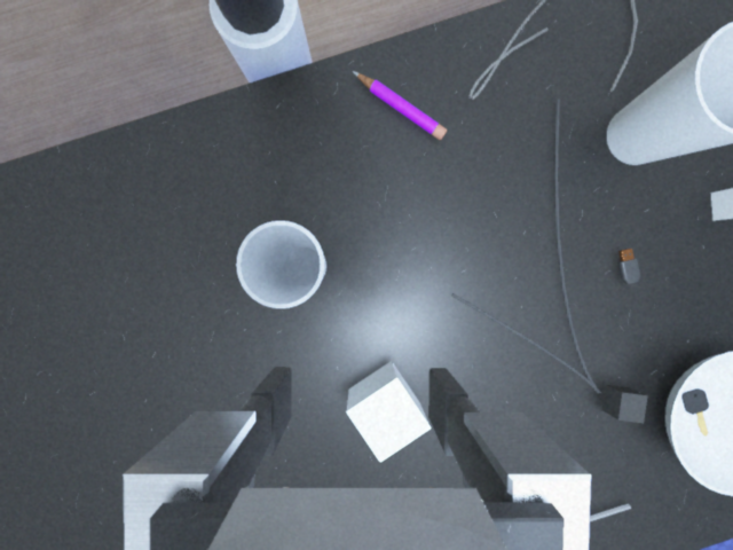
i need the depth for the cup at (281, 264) It's 13.1 inches away.
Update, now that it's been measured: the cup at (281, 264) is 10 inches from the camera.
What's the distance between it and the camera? I'll go with the given 10 inches.
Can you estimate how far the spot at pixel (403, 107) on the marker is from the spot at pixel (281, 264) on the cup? I get 6.3 inches.
